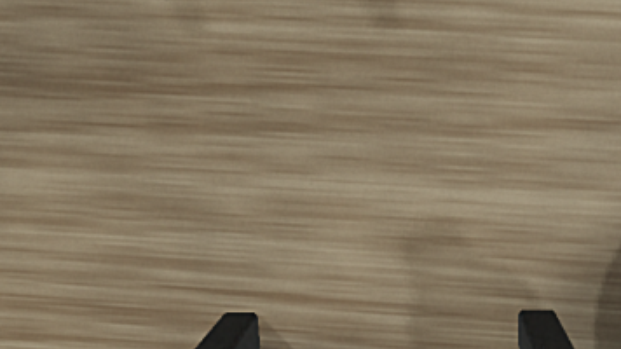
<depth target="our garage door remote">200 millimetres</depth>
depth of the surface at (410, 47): 196 millimetres
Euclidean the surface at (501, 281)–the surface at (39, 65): 233 millimetres
